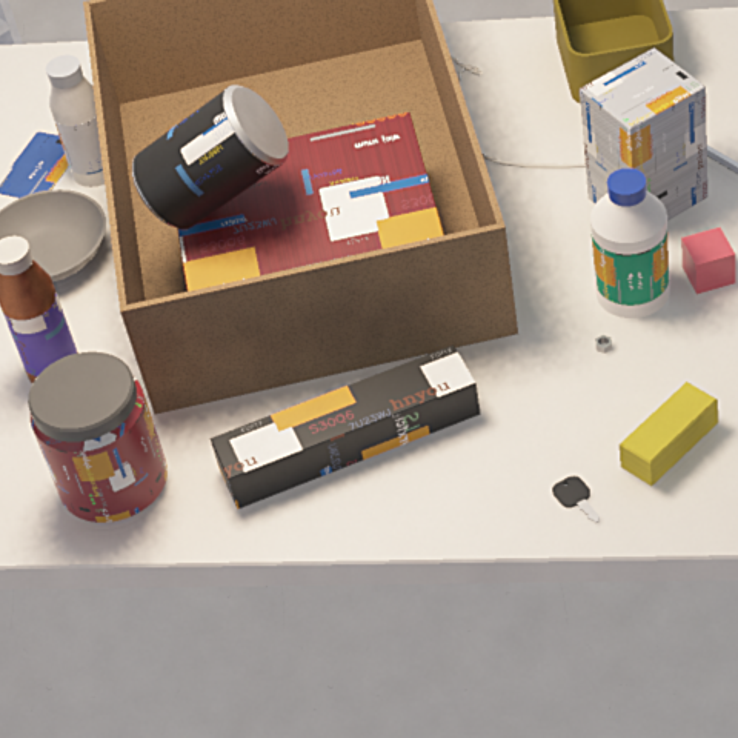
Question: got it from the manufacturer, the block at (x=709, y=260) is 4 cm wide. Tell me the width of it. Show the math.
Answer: Real size ~ 4.0 cm (given)
There's nothing to calculate: the width is 4.0 cm.
